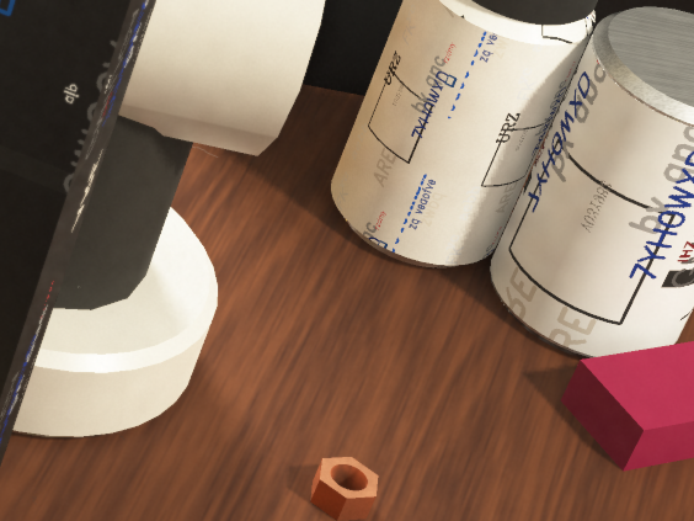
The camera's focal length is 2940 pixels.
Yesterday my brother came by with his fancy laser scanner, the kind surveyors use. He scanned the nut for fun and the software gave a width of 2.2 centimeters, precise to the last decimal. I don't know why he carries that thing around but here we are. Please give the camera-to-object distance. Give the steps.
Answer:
Real size ≈ 2.2 cm (your figure)
Opposite edges: (315, 476), (373, 501)
Size in the image = √((373 − 315)² + (501 − 476)²) = 63 px
Depth = focal length × real size / size in the image = 2940 × 2.2 / 63 = 102.7 cm
